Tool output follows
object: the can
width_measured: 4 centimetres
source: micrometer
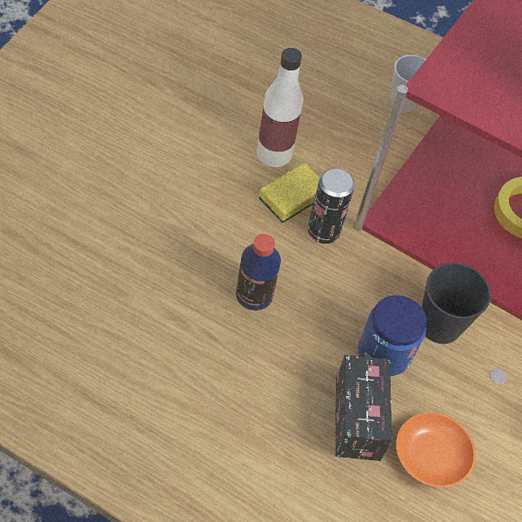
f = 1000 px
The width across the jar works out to 6 centimetres.
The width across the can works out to 4 centimetres.
